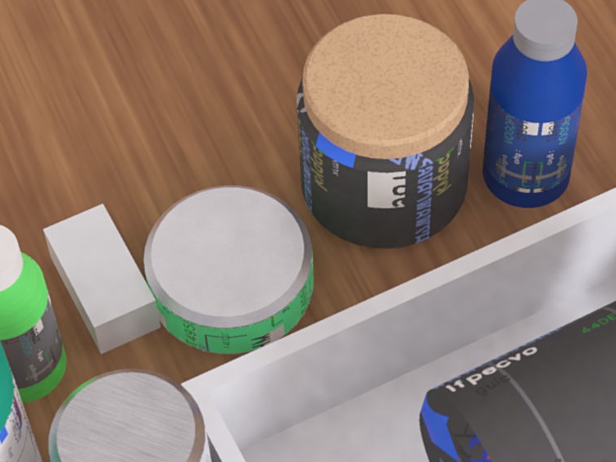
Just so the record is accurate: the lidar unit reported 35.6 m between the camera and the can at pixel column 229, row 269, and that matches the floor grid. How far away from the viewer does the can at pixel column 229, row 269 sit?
I think there's been a mix-up: it looks like 35.6 inches, not 35.6 m.
